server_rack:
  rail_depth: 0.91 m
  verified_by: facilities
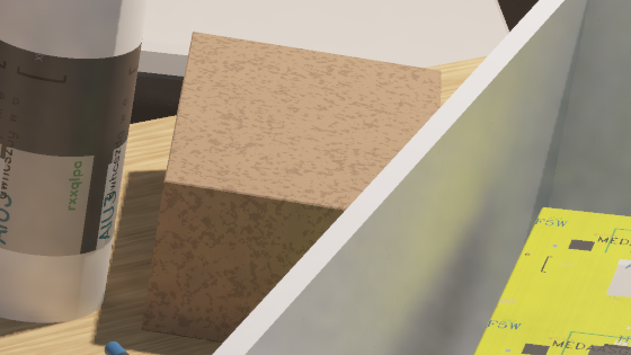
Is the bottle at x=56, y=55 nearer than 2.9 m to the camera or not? Yep.
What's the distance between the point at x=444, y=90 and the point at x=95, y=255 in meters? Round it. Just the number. 0.5
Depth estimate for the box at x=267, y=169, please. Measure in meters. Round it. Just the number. 2.1
